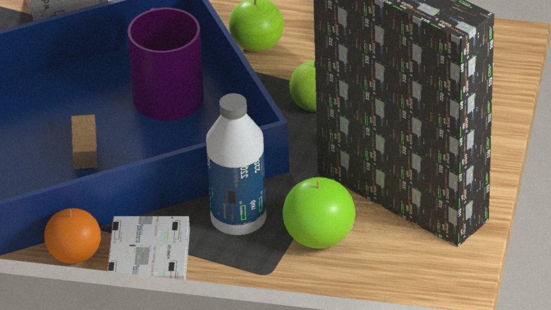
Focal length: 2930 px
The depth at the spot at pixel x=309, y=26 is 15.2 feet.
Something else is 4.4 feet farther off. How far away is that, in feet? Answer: 19.6 feet
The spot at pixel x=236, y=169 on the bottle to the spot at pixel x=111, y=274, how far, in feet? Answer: 1.4 feet
